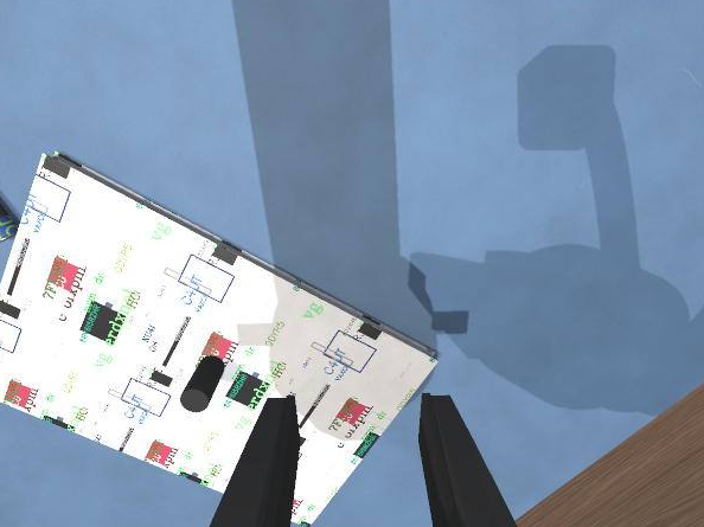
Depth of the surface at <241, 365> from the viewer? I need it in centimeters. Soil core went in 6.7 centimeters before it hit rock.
24.6 cm
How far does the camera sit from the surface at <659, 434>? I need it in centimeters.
108 cm
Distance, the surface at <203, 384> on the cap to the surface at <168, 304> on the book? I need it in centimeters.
4.9 cm
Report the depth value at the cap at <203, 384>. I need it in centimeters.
21.9 cm
